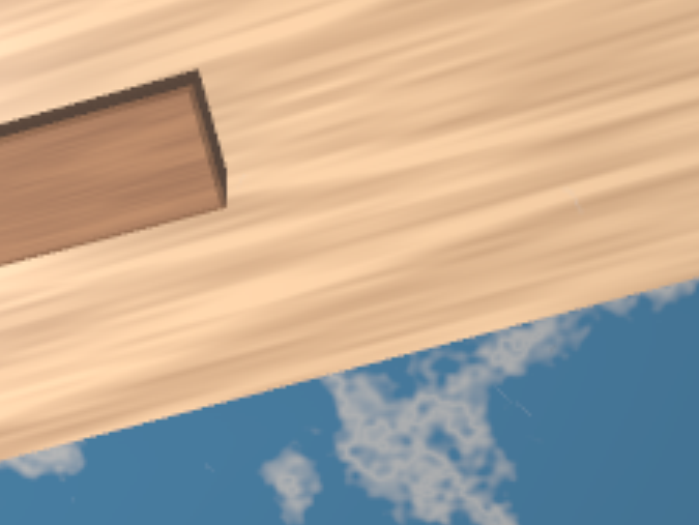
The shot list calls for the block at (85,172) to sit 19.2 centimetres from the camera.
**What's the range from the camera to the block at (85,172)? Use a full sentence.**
The range from the camera to the block at (85,172) is 16.2 centimetres.

